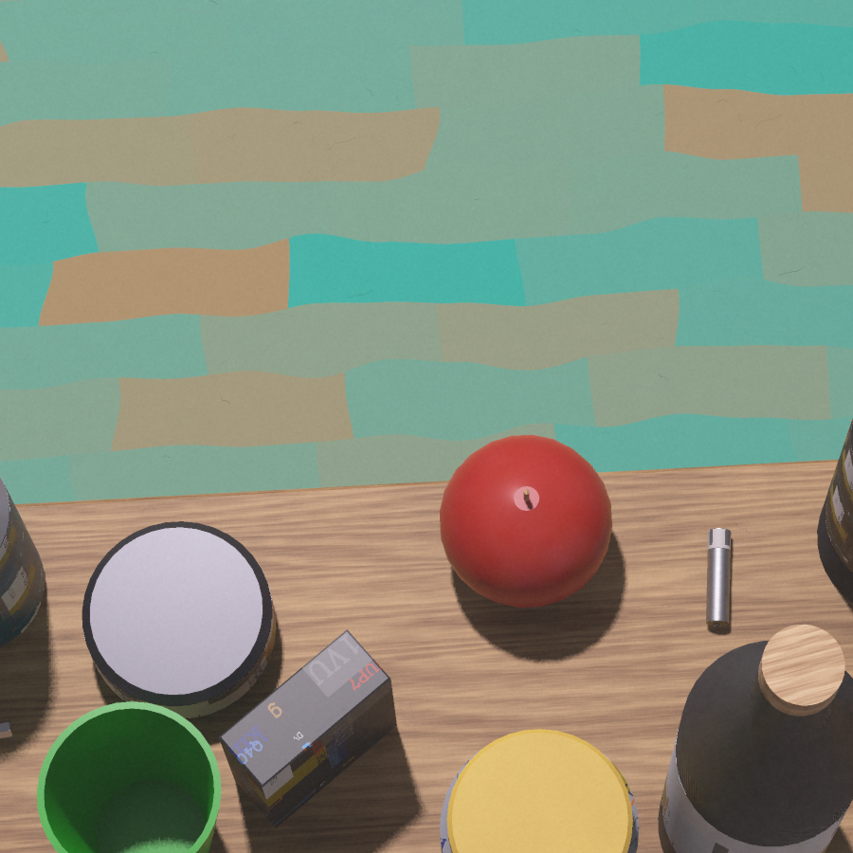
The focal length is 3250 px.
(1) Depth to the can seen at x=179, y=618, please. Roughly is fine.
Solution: 1.4 m
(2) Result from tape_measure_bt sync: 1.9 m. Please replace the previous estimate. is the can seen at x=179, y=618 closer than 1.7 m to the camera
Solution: Nope
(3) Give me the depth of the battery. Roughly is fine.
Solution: 1.9 m
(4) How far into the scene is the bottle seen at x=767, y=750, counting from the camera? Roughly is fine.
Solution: 1.6 m
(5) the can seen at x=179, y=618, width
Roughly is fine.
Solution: 0.1 m
